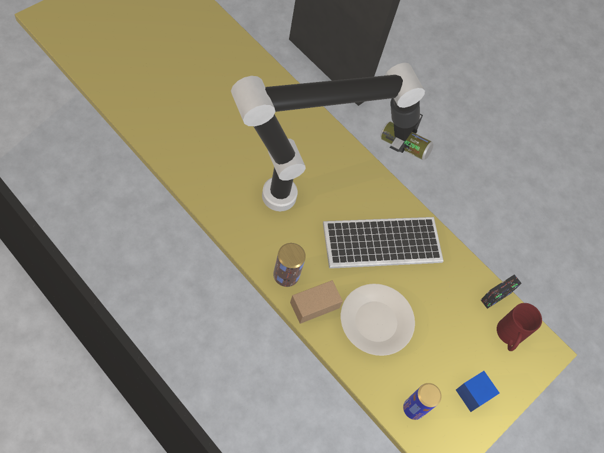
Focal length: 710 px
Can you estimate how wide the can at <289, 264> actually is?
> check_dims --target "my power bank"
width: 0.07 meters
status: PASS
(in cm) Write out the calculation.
Distance ~ 166.9 cm
Edge pixels: (276, 260), (302, 268)
Apparent size = sqrt((302 - 276)**2 + (268 - 260)**2) = 27 px
Physical size = distance * apparent size / focal length = 166.9 * 27 / 710 = 6.3 cm
